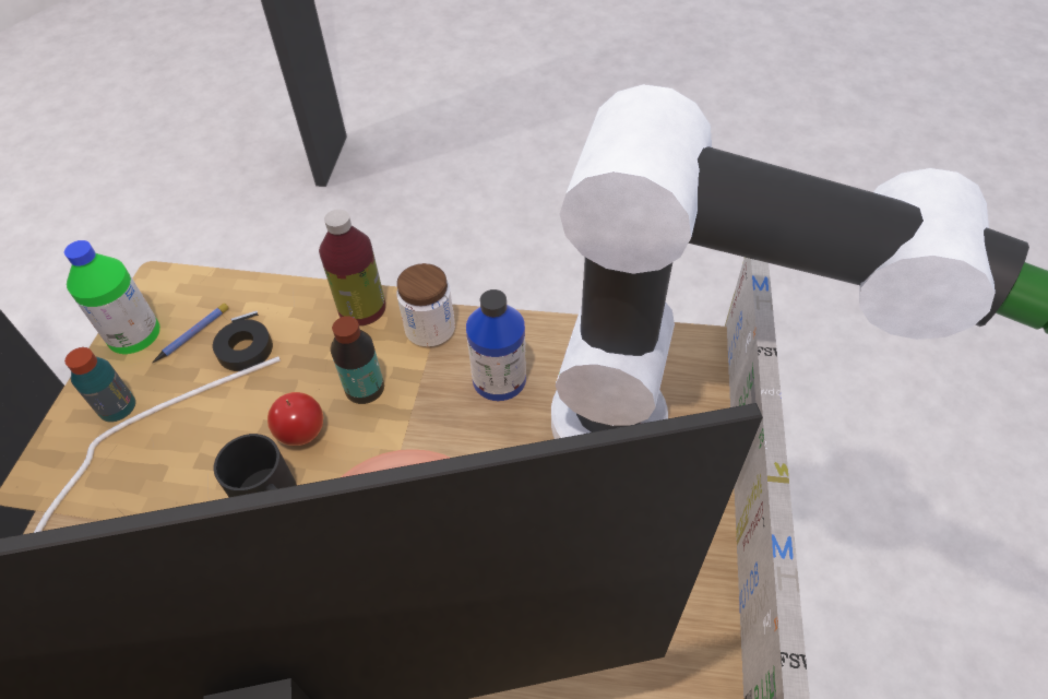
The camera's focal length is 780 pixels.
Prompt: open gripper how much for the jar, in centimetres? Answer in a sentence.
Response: The width across the jar works out to 6.5 centimetres.

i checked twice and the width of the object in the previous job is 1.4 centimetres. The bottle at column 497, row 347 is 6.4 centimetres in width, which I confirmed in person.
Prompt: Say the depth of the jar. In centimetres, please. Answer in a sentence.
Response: The distance from the camera to the jar is 95.6 centimetres.

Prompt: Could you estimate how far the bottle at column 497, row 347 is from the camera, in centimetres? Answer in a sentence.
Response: The camera is separated from the bottle at column 497, row 347 by 88.5 centimetres.

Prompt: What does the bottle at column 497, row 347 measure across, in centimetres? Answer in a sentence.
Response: The bottle at column 497, row 347 has a width of 6.4 centimetres.

